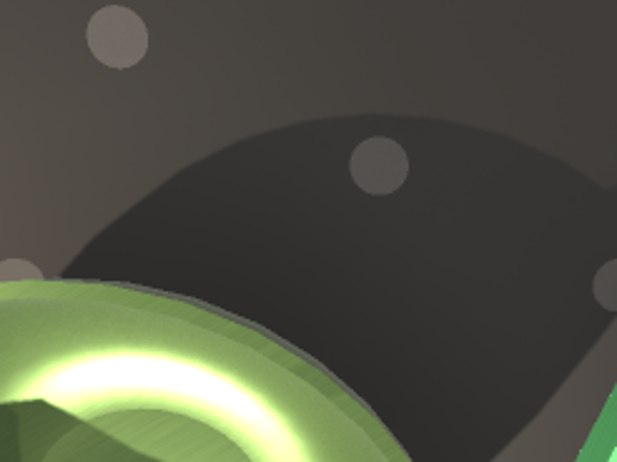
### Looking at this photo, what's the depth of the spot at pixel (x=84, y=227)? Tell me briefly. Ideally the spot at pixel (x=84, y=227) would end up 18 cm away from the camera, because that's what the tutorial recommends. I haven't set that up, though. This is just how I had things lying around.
17.9 cm or so.

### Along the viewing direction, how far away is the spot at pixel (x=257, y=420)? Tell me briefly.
Approximately 18 cm.

